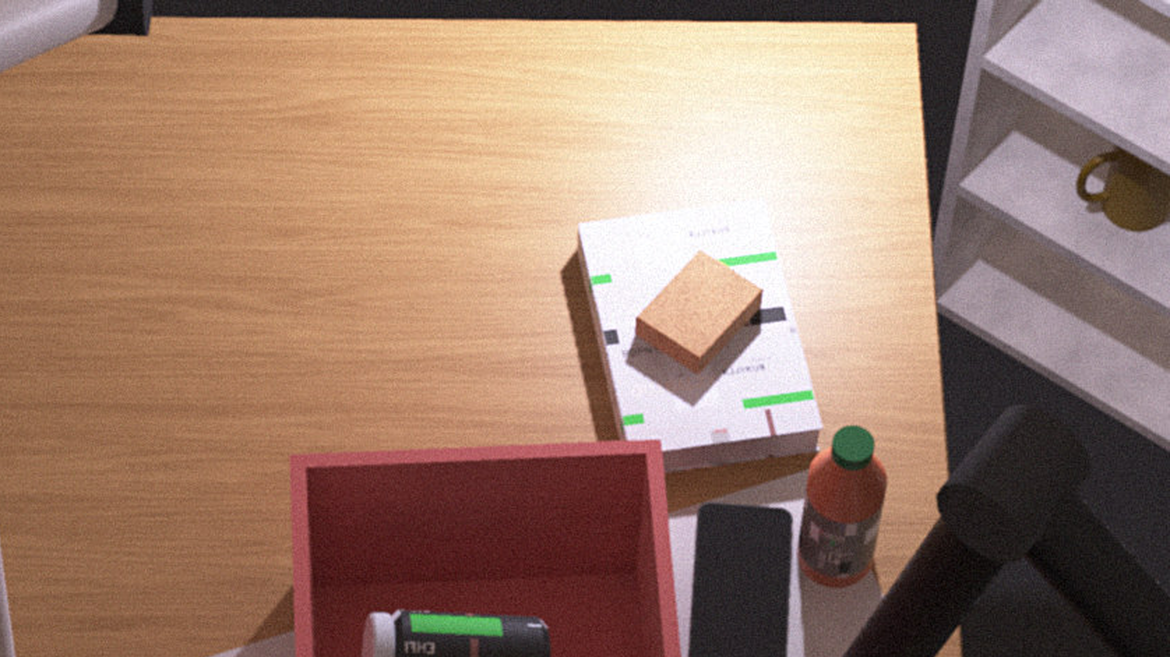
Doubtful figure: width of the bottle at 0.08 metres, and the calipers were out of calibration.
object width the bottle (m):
0.05
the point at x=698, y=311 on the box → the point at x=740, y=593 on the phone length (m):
0.22
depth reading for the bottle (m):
2.68
